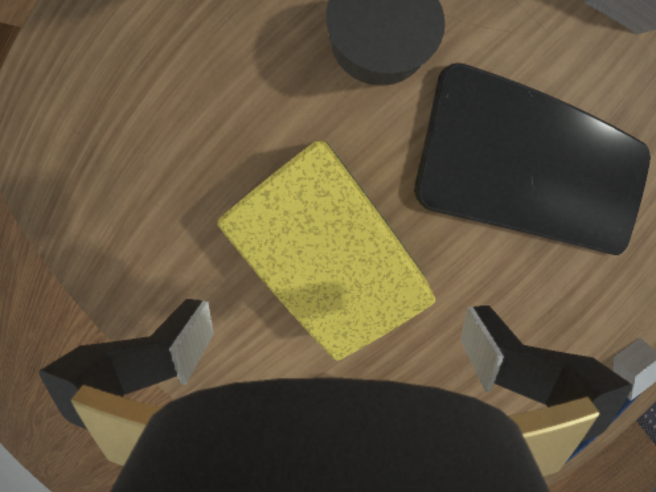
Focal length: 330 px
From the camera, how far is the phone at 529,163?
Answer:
The depth at the phone at 529,163 is 14.1 cm.
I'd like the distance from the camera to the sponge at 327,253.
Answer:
The z-distance from the camera to the sponge at 327,253 is 13.8 cm.
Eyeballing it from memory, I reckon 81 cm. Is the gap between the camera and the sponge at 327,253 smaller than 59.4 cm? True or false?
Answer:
True.
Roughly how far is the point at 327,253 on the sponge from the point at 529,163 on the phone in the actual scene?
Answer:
A straight line from the point at 327,253 on the sponge to the point at 529,163 on the phone would be 10.8 cm long.
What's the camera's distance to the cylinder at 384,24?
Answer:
The depth at the cylinder at 384,24 is 10.6 cm.
